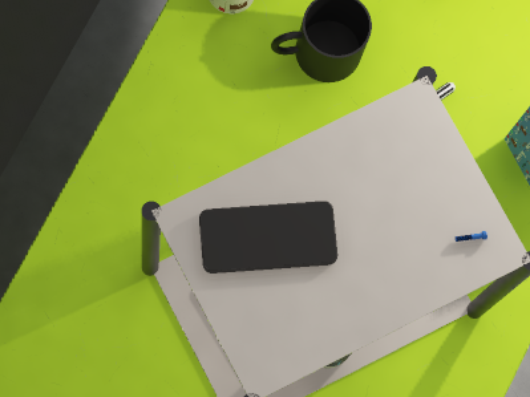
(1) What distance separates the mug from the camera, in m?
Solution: ~2.04 m.
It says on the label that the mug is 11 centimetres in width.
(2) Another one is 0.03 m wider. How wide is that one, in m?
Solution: 0.14 m.
